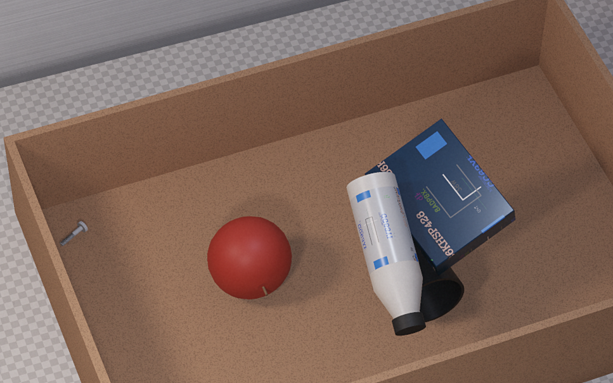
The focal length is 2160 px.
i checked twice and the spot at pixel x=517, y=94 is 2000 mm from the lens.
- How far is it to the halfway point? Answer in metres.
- 1 metre.
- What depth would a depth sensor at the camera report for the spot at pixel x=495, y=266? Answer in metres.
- Around 1.88 metres.
